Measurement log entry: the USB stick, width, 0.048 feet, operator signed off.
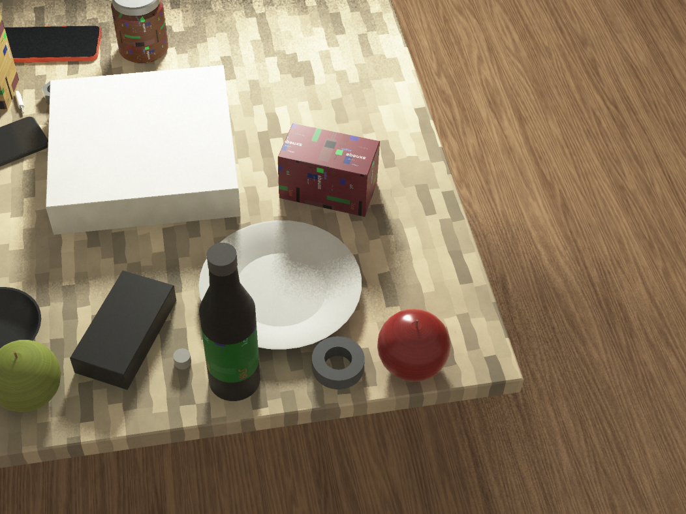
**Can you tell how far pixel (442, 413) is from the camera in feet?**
6.3 feet

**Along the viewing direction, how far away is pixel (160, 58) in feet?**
5.2 feet

